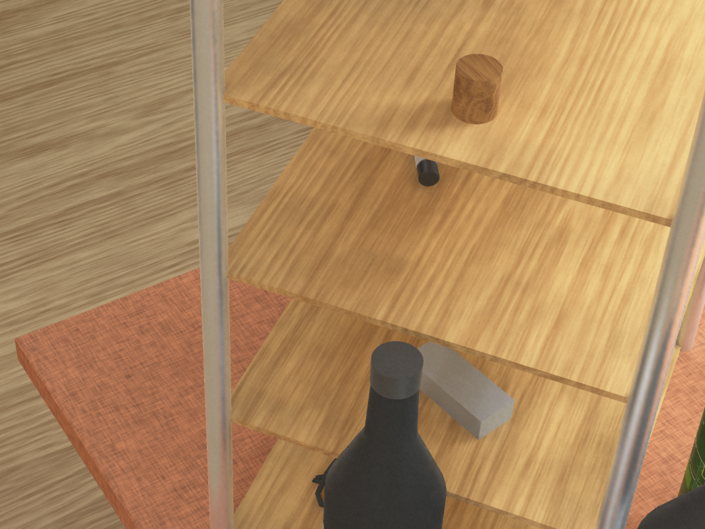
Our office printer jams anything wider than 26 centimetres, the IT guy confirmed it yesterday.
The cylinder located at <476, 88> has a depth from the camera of 80.2 centimetres.
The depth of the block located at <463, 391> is 101.5 centimetres.
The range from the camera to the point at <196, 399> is 121.3 centimetres.
